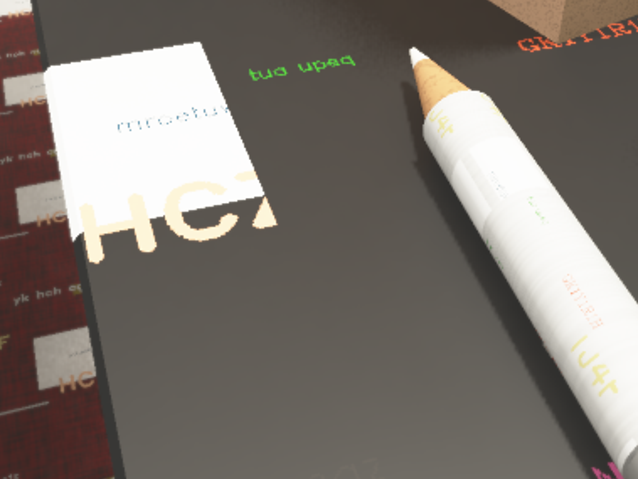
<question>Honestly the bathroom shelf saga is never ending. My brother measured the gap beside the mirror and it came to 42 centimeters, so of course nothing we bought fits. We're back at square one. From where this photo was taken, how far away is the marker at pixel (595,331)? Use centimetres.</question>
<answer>16.5 centimetres.</answer>
